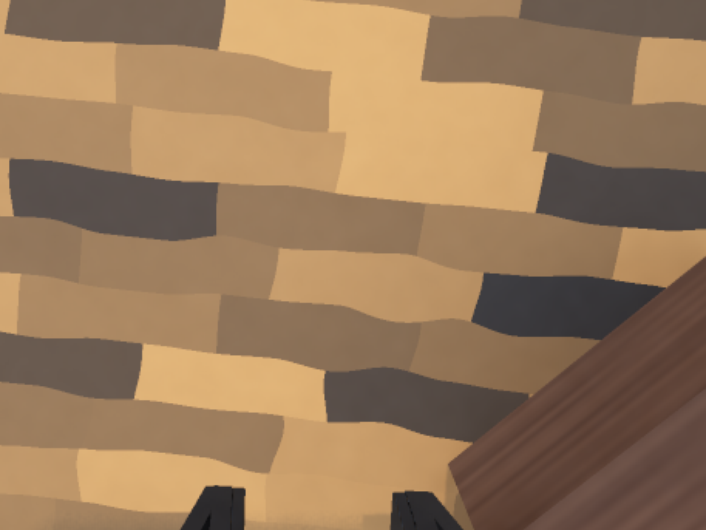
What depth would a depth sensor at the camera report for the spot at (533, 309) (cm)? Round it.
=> roughly 16 cm
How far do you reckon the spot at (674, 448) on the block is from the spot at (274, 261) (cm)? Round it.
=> roughly 6 cm
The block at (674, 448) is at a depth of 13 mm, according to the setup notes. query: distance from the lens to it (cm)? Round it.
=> 13 mm can't be right. It looks like about 13 cm.
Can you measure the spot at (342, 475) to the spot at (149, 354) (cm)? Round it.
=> roughly 4 cm
